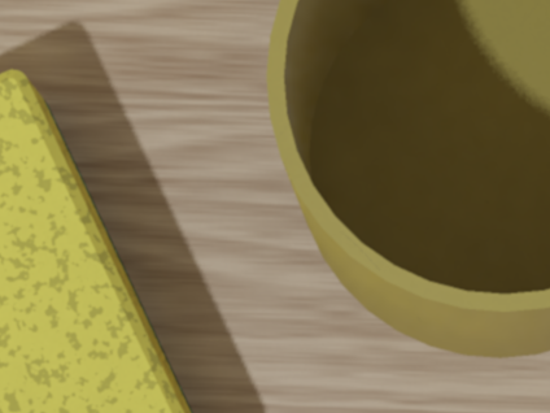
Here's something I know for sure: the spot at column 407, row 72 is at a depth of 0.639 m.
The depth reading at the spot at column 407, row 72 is 0.639 m.
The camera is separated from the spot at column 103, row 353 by 0.604 m.
